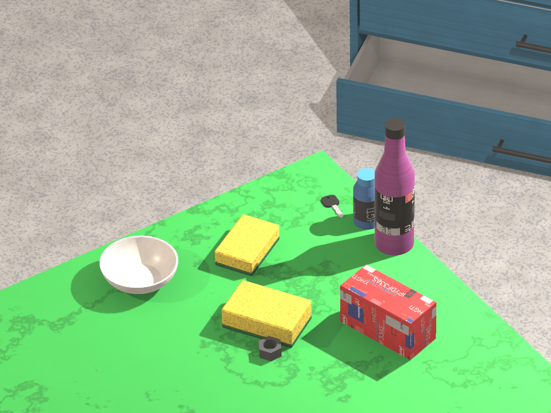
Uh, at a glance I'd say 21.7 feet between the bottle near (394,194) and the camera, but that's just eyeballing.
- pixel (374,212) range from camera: 15.9 feet.
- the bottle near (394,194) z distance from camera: 15.6 feet.
